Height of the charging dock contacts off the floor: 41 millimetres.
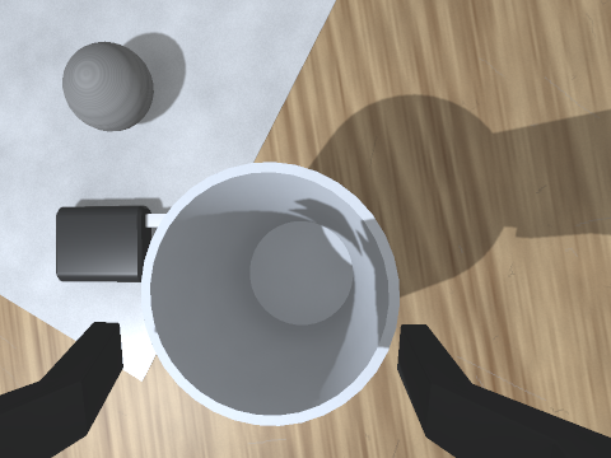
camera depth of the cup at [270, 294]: 233 millimetres
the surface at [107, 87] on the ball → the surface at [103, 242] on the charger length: 71 millimetres
